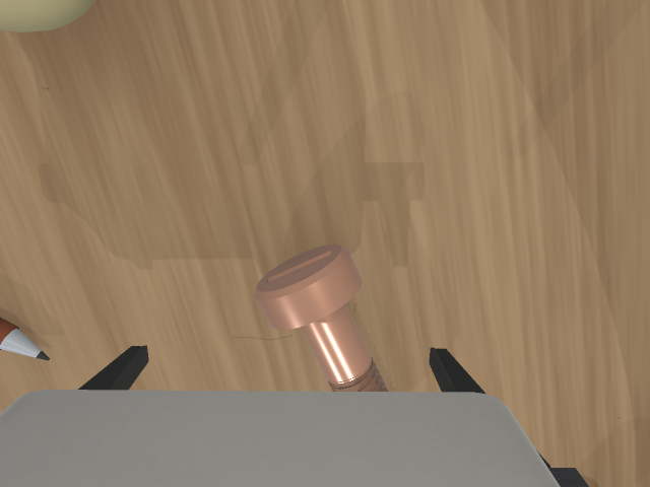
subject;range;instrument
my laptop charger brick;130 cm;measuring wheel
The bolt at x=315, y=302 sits 13.7 cm from the camera.
